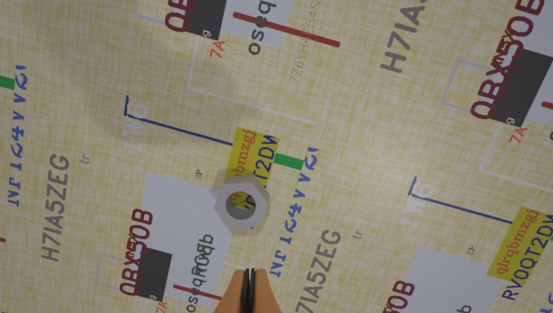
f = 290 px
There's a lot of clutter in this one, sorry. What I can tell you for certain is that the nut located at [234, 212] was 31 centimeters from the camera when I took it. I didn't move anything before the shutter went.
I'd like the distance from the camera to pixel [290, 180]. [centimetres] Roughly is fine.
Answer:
31 centimeters
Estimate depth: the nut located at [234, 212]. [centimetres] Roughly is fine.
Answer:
31 centimeters
